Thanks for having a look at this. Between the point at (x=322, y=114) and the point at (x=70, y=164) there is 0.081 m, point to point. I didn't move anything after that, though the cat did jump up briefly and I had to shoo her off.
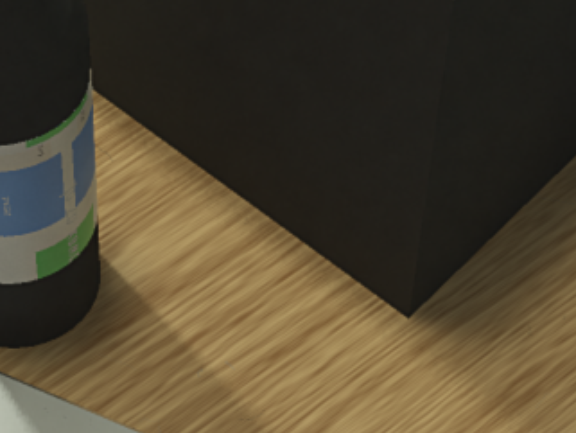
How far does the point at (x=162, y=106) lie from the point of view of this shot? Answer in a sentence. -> The camera is 0.767 m from the point at (x=162, y=106).
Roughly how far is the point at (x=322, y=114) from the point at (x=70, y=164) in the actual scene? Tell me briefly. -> 0.081 m
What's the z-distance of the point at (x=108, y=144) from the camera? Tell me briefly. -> 0.78 m from the camera.
